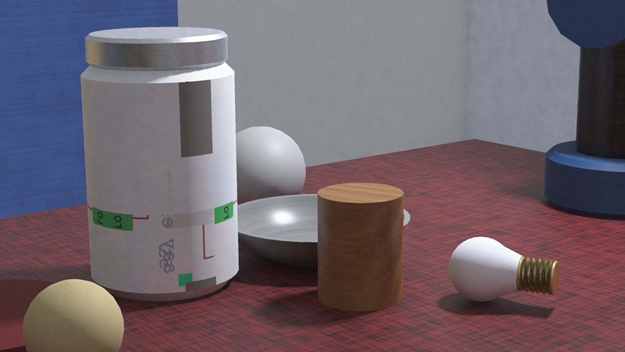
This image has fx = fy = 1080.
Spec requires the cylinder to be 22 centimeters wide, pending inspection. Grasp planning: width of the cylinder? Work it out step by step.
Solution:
Depth ≈ 51.6 cm
Edges: (318, 247), (402, 247)
Apparent size = 402 − 318 = 84 px
True size = depth × apparent size / focal length = 51.6 × 84 / 1080 = 4.0 cm
